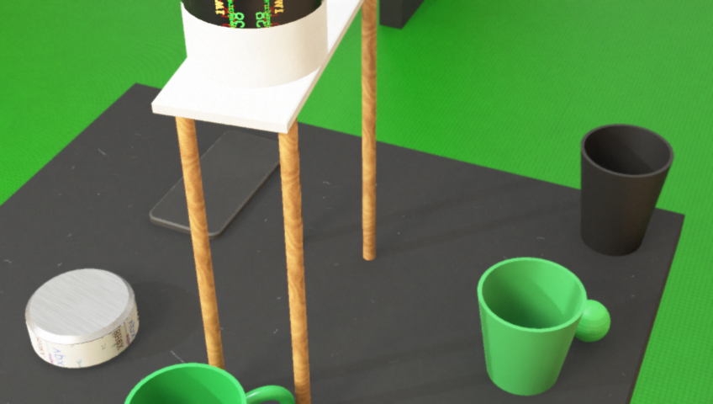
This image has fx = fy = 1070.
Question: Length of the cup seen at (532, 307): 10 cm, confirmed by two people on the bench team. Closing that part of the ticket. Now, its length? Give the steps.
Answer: Real size = 10.0 cm (from the question)
No estimate is needed, so the answer is 10.0 cm.
